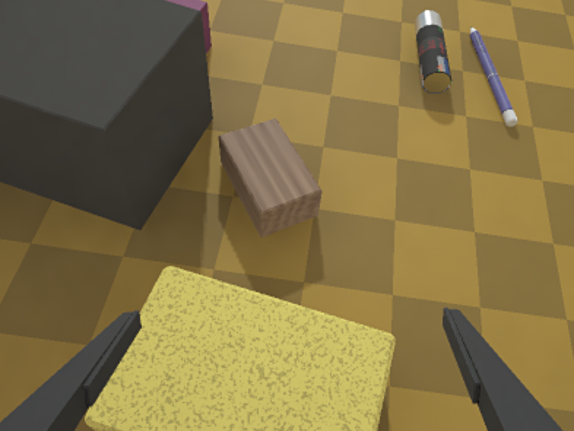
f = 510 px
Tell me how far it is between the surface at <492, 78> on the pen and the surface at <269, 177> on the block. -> 7.9 inches
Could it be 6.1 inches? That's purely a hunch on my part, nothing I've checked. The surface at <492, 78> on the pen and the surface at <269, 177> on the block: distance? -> 7.9 inches
